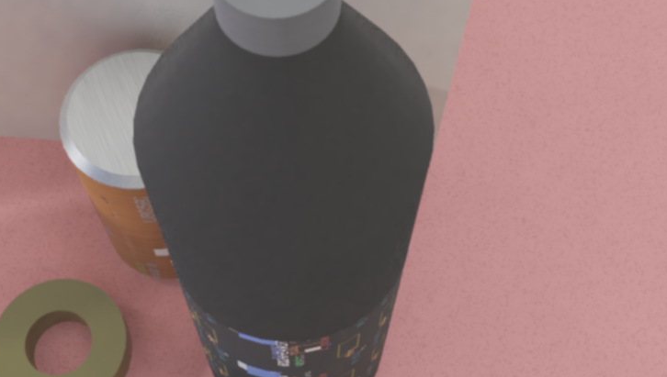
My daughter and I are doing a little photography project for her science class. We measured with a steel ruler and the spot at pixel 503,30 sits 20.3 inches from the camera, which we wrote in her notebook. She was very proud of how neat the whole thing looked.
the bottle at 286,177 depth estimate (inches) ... 9.1
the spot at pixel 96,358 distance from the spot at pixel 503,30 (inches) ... 10
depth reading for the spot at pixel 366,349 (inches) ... 14.1
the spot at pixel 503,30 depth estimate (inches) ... 20.3
